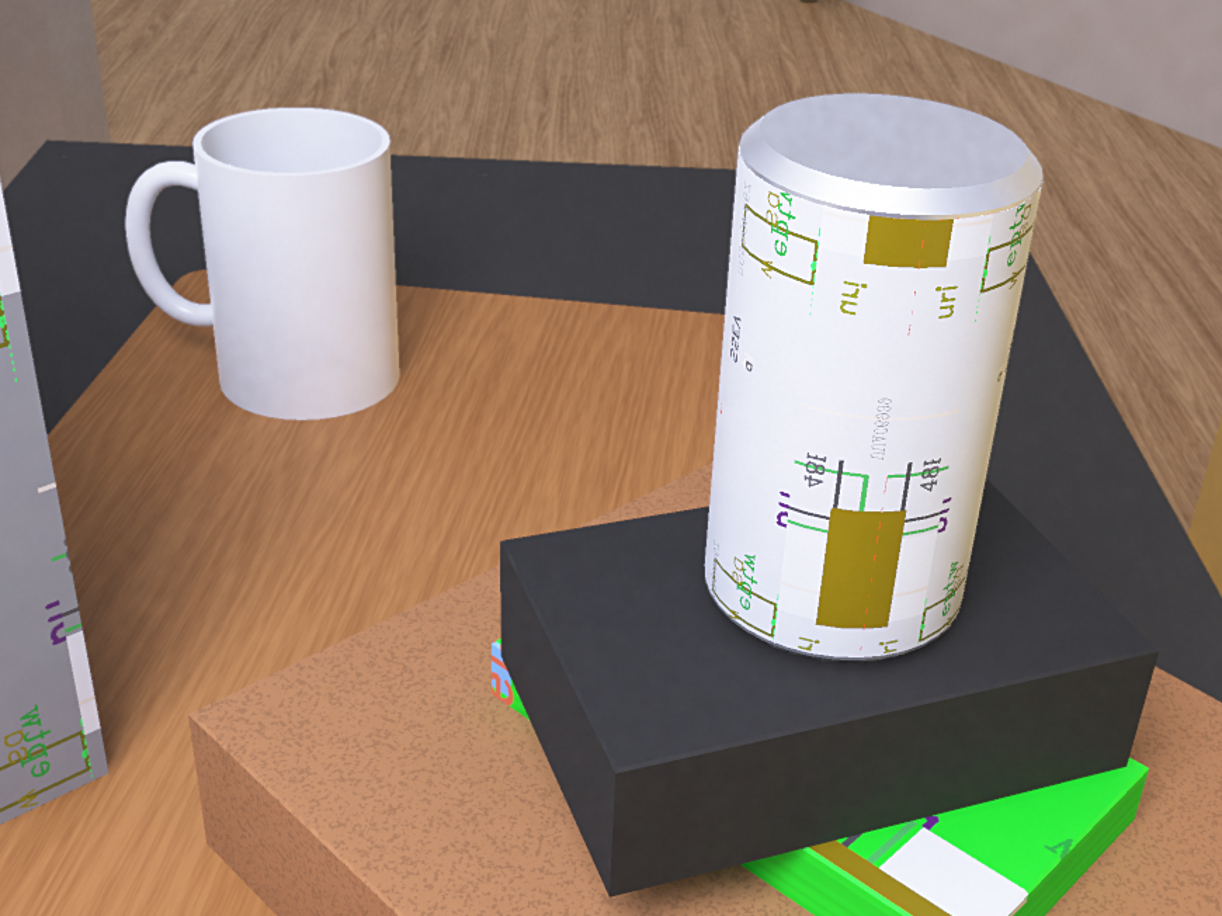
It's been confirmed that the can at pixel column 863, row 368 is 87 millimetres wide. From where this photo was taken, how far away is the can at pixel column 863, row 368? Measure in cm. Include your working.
True span ≈ 8.7 cm (your figure)
Endpoints: (720, 362), (1001, 394)
Span in pixels = √((1001 − 720)² + (394 − 362)²) = 283 px
Focal length ≈ 1560 px
Depth = focal length × true span ÷ span in pixels = 1560 × 8.7 ÷ 283 = 48.0 cm
